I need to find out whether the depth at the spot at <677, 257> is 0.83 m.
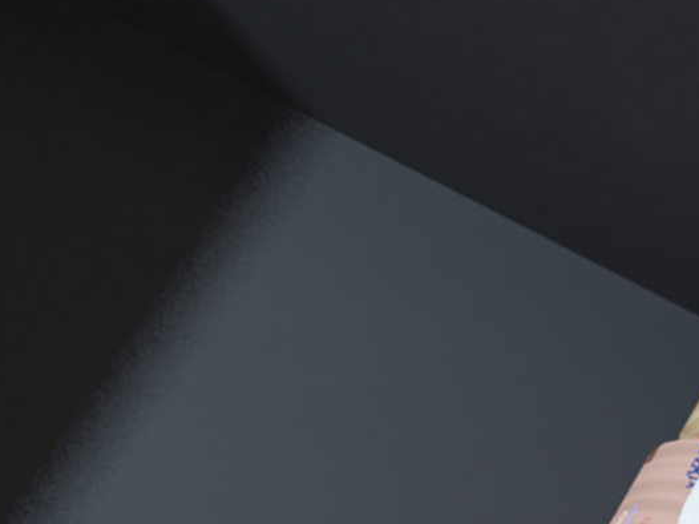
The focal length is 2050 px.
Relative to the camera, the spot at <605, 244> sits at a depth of 0.412 m.
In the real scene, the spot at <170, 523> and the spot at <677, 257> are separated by 0.112 m, point to point.
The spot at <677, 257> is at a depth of 0.399 m.
